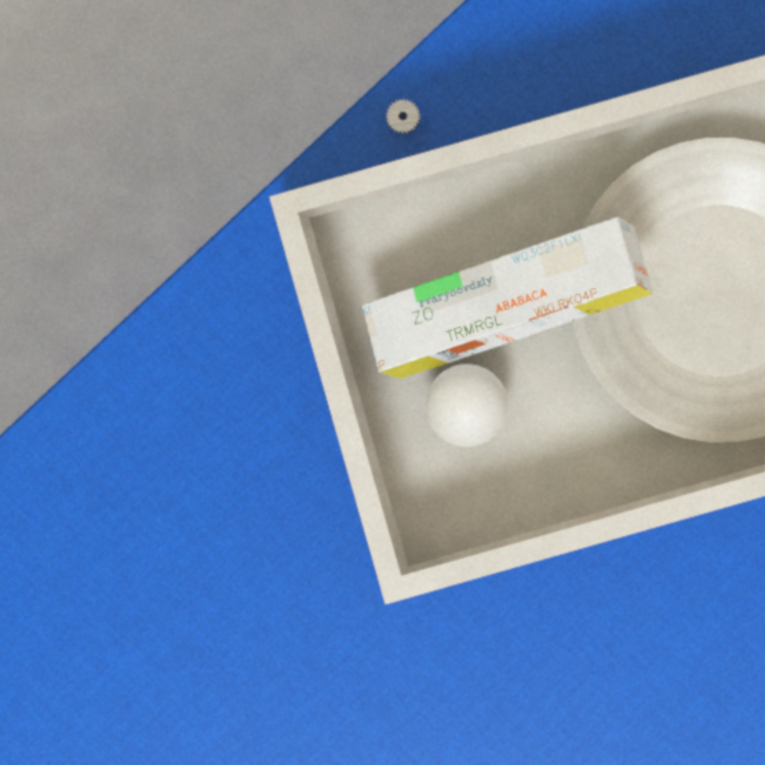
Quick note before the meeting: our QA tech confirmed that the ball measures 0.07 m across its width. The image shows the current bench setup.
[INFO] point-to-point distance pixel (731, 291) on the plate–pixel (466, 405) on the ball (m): 0.26
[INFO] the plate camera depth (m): 2.33
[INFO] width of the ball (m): 0.07
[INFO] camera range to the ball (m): 2.27
